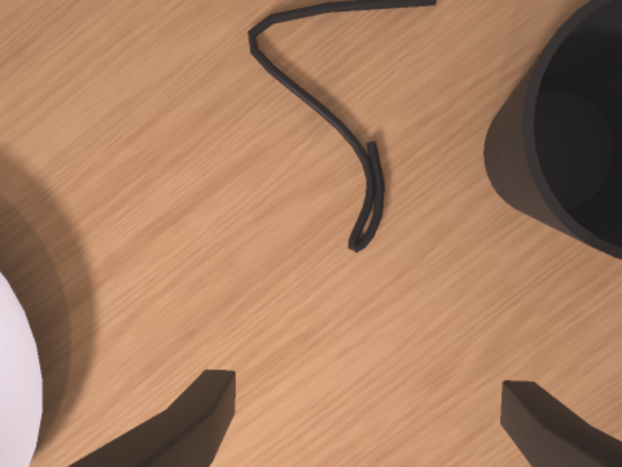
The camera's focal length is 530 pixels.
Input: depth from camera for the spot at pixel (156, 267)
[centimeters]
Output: 22.3 centimetres
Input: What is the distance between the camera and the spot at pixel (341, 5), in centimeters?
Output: 21.2 centimetres
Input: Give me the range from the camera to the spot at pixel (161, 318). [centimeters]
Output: 22.4 centimetres
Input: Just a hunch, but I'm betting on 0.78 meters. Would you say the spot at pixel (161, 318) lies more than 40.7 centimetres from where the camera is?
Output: nope
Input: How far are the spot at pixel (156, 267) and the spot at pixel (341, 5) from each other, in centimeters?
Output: 13.2 centimetres
